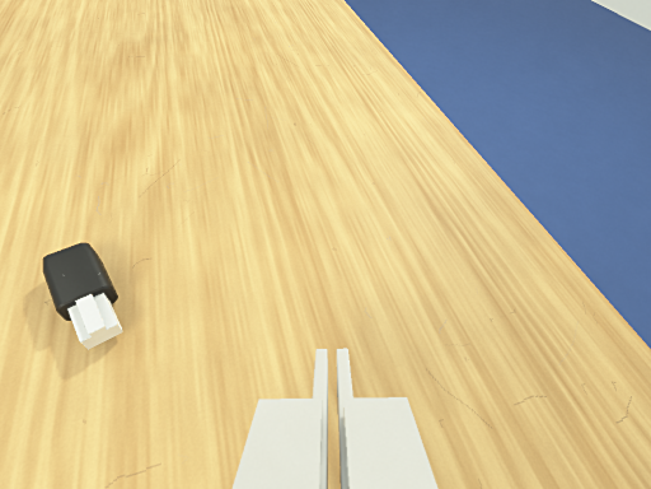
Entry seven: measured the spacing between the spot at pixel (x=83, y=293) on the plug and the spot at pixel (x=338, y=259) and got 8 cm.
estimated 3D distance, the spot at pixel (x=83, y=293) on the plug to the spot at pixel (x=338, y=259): 8 cm
